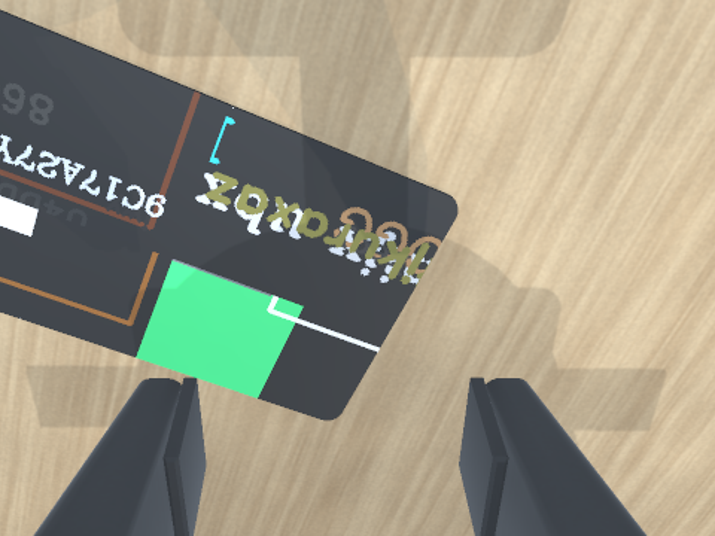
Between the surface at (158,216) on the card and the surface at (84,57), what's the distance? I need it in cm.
roughly 2.8 cm
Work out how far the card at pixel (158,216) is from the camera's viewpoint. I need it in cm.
roughly 12.2 cm
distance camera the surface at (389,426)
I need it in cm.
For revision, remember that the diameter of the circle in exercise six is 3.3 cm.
roughly 14.8 cm
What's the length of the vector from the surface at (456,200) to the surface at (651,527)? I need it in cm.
roughly 9.5 cm
